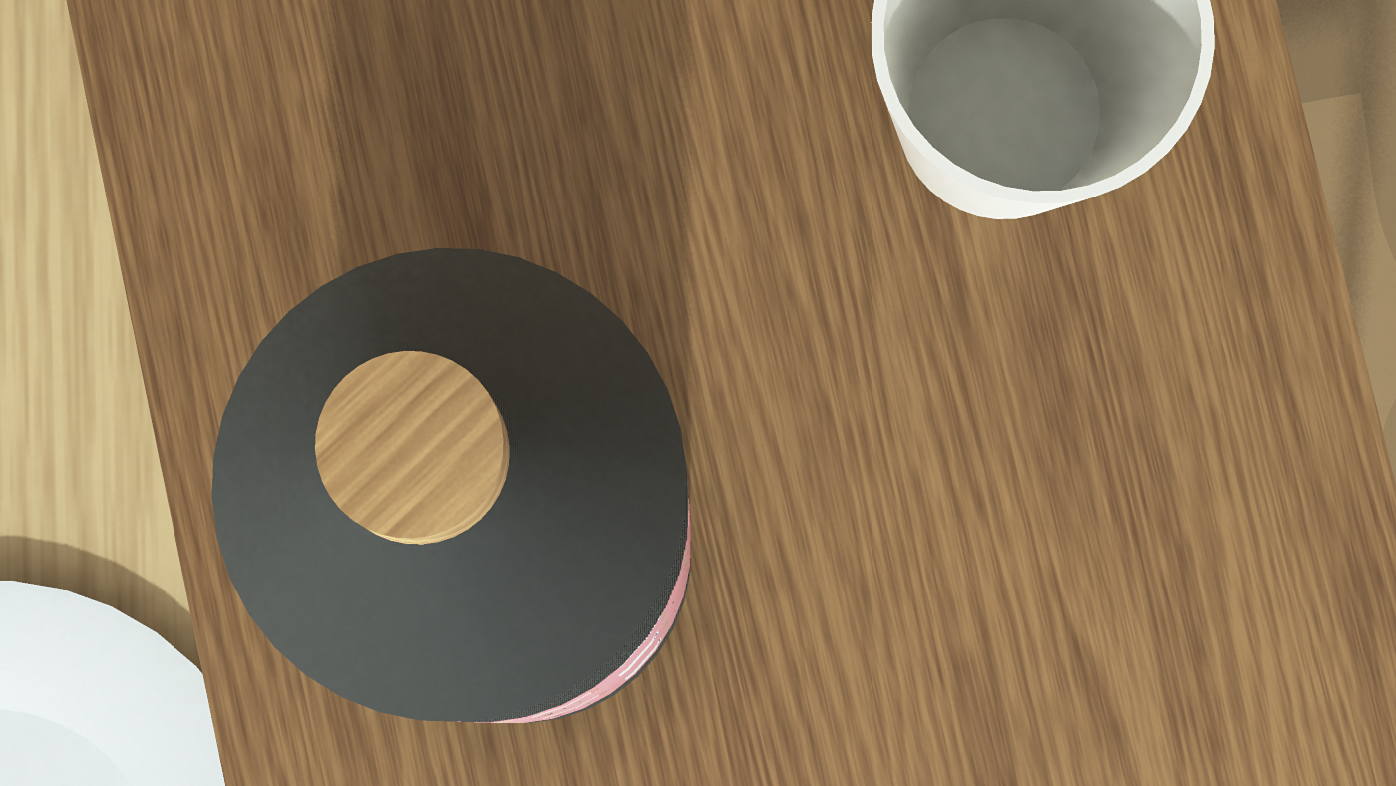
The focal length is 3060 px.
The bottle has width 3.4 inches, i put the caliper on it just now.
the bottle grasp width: 3.4 inches
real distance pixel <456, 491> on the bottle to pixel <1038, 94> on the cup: 13.9 inches
